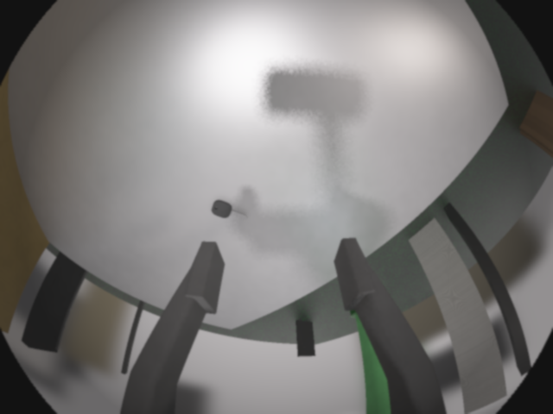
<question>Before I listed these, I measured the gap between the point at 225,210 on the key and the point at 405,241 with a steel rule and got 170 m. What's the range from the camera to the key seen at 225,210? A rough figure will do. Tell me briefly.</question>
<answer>Looks like 20 cm.</answer>
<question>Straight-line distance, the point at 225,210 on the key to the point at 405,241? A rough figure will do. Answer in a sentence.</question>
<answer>That 170 m doesn't fit this picture. I'd estimate 169 cm.</answer>
